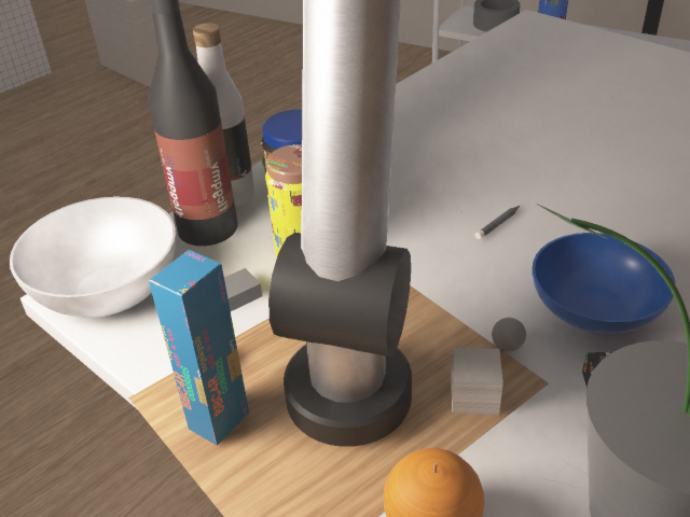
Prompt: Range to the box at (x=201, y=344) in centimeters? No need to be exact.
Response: 64

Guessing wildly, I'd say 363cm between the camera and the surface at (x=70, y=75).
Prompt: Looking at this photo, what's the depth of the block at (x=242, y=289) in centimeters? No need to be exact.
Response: 86

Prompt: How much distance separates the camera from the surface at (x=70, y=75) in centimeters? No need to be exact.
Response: 352

